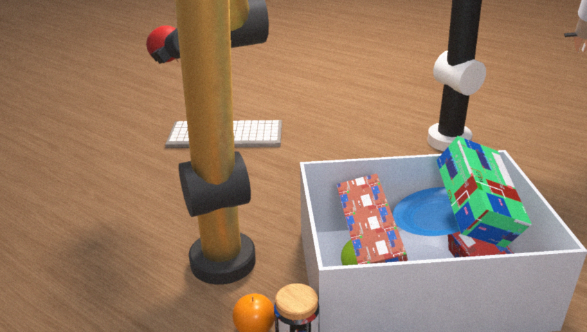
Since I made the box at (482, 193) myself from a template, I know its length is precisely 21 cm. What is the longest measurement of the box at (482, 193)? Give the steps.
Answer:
Physical span = 21.0 cm (from the question)
Answer: 21.0 cm
